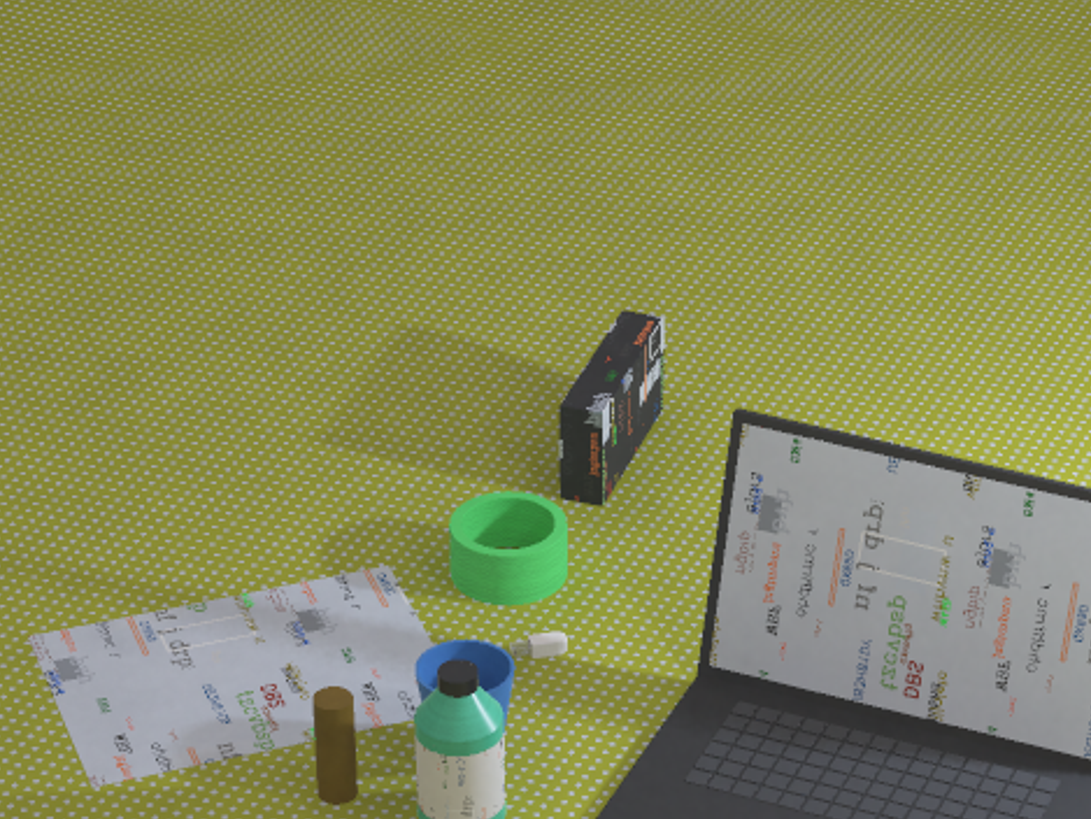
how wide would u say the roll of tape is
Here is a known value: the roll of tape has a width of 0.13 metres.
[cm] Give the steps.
True size = 13.0 cm, as given
So the width is 13.0 cm.
